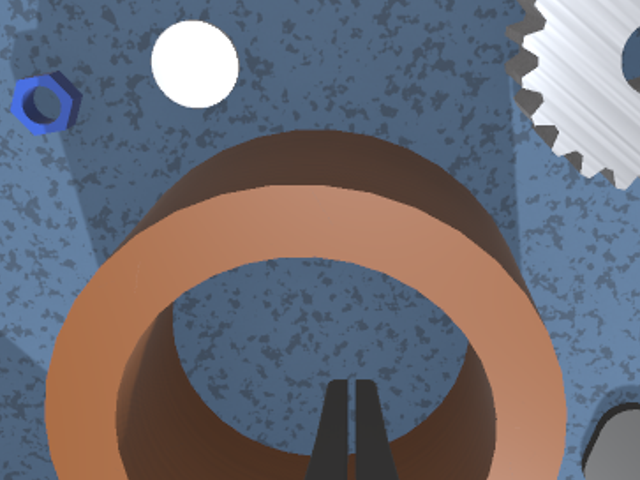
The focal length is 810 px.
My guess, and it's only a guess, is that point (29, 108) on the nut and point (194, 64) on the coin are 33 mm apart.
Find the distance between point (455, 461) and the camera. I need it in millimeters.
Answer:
186
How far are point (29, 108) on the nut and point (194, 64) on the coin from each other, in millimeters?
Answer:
40
